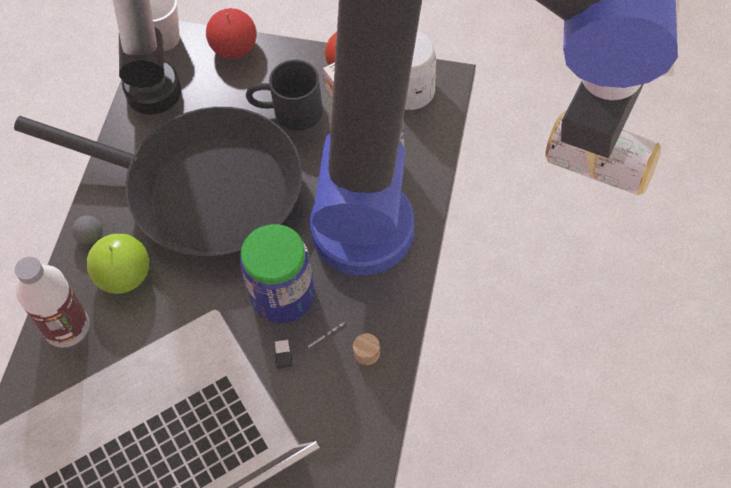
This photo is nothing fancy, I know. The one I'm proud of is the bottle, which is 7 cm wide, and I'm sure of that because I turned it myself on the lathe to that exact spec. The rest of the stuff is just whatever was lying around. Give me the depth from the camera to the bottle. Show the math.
Actual size = 7.0 cm (your figure)
Edges: (28, 314), (70, 287)
Size in the image = sqrt((70 - 28)^2 + (314 - 287)^2) = 50 px
Focal length: about 1090 px
Depth = focal length * actual size / size in the image = 1090 * 7.0 / 50 = 152.6 cm
